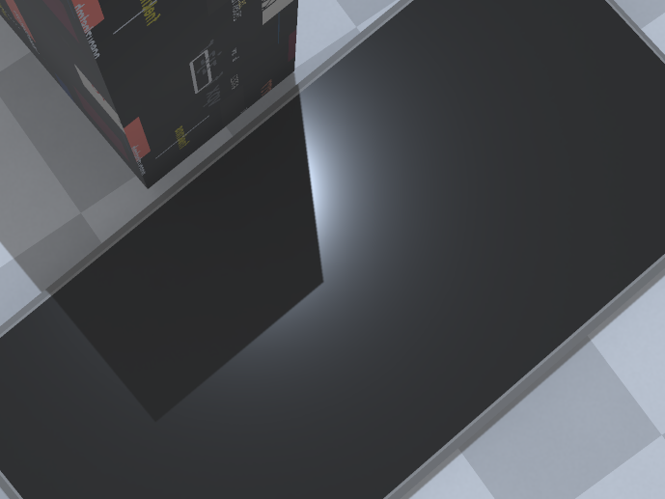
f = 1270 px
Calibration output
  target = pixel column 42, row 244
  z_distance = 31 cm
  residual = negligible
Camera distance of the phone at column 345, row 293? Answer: 30 cm
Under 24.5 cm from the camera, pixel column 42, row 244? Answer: No
